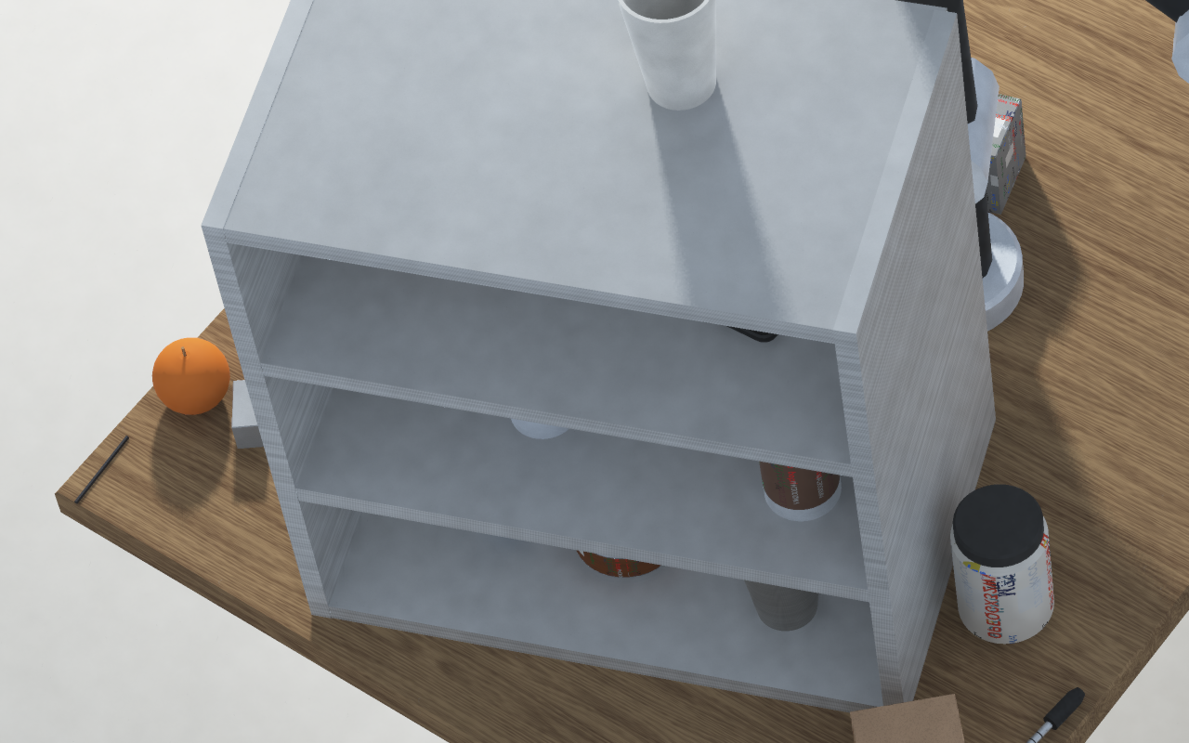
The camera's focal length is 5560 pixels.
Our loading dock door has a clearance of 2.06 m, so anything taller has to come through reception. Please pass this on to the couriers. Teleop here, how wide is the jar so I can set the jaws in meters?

Roughly 0.07 m

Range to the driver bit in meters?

Roughly 4.38 m

